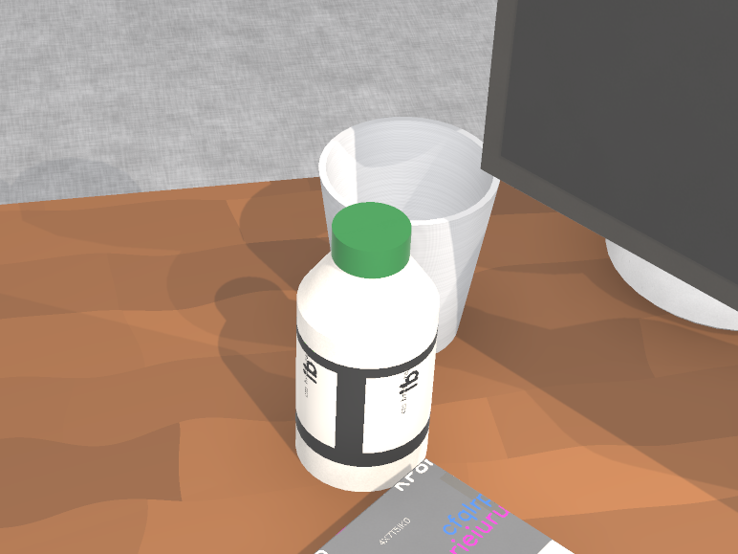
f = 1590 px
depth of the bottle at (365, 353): 60.2 centimeters
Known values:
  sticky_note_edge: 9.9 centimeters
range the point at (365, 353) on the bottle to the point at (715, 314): 20.3 centimeters
